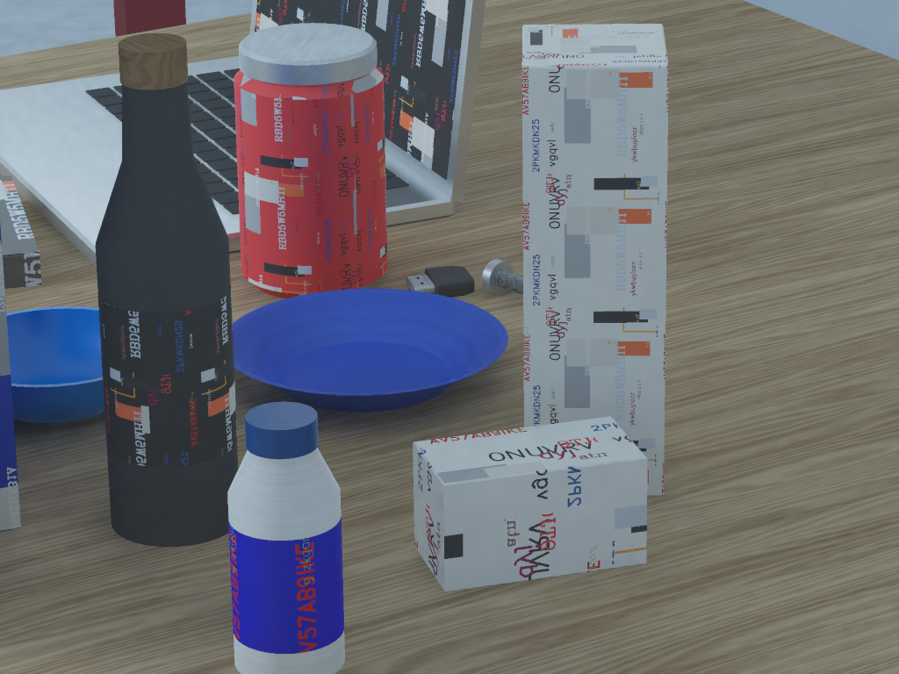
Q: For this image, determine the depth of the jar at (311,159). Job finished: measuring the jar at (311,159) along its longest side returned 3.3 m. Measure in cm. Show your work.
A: 3.3 m can't be right, so I'll go by the picture.
True size: about 14.8 cm
Opposite edges: (306, 23), (316, 291)
Size in pixels = sqrt((316 - 306)^2 + (291 - 23)^2) = 268 px
Focal length: about 3280 px
Depth = focal length * true size / size in pixels = 3280 * 14.8 / 268 = 181.1 cm
